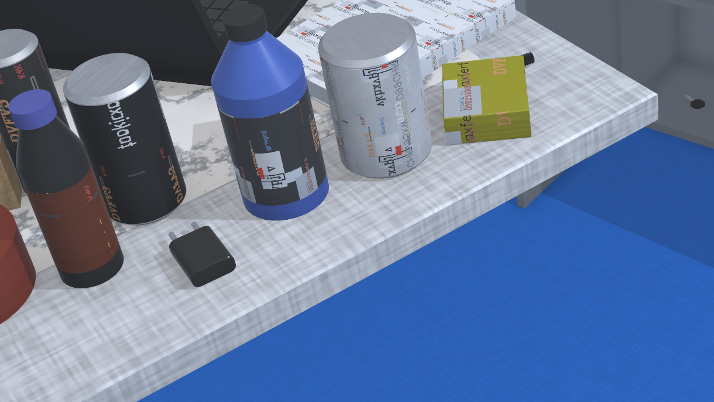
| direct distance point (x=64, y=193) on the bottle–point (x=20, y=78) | 12.7 cm |
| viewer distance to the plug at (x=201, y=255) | 95.2 cm |
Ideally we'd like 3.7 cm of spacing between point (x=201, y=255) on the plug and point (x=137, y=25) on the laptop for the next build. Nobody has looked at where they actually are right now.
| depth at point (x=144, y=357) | 90 cm |
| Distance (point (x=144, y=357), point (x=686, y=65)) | 182.3 cm |
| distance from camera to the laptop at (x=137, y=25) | 111 cm |
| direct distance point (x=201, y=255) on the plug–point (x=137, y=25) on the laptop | 25.8 cm |
